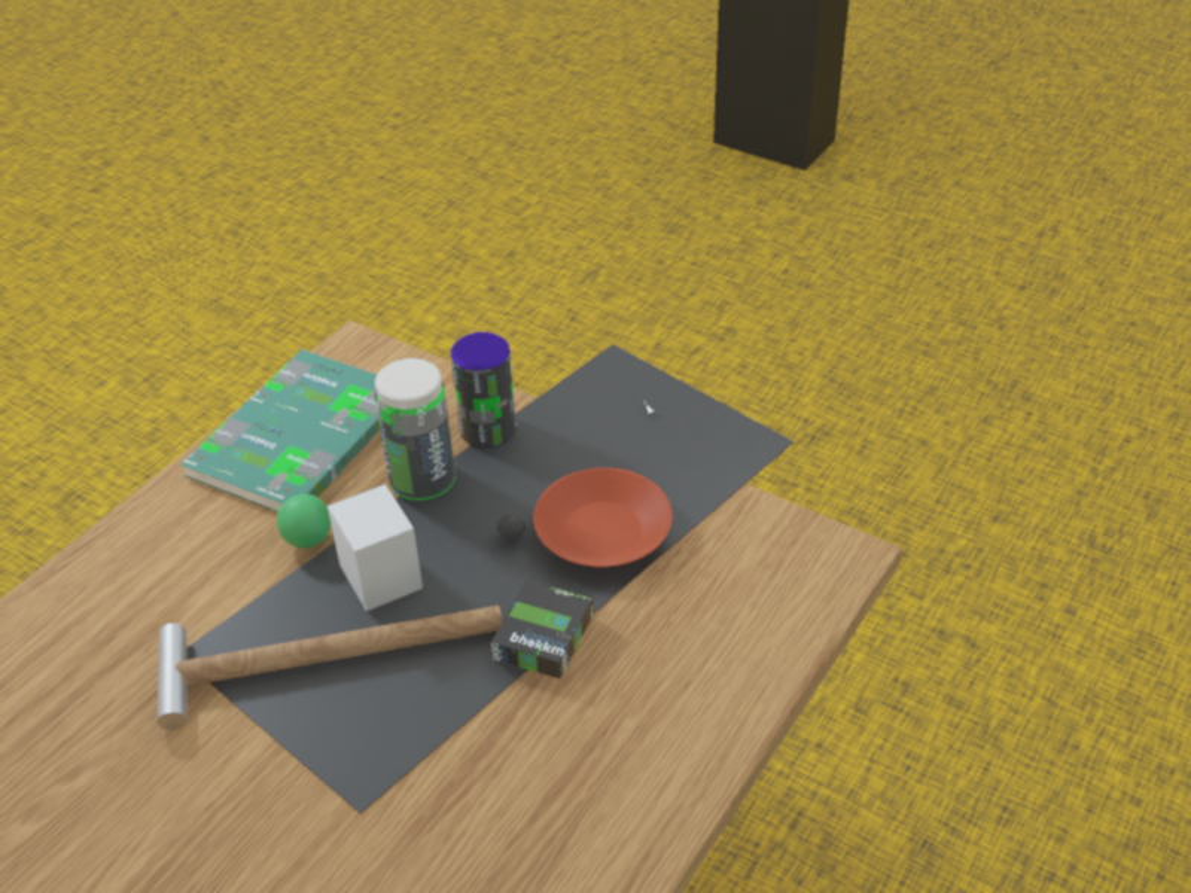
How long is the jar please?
I make the jar about 0.16 m.
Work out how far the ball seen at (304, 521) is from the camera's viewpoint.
It's roughly 1.47 m from the lens.
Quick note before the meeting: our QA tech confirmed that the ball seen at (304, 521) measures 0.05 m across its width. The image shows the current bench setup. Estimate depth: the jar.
1.39 m from the camera.
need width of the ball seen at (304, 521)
0.05 m
